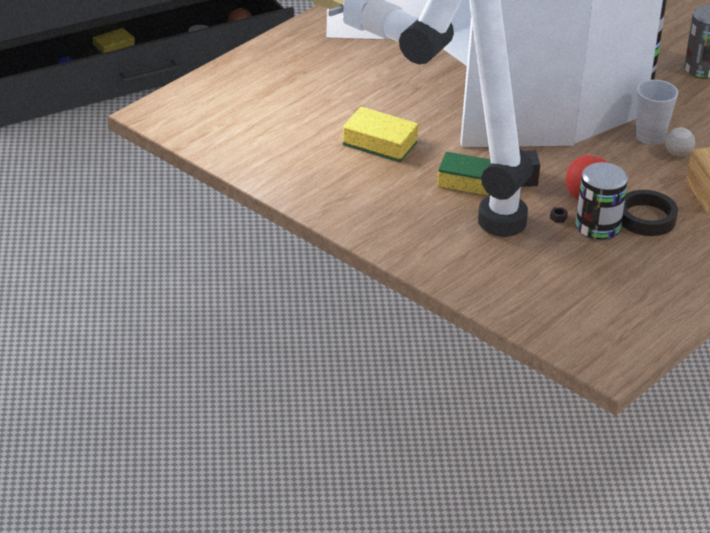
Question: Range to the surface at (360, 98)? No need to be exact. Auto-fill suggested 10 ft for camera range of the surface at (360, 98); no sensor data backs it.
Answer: 12 ft

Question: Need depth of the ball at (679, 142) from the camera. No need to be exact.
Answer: 12 ft

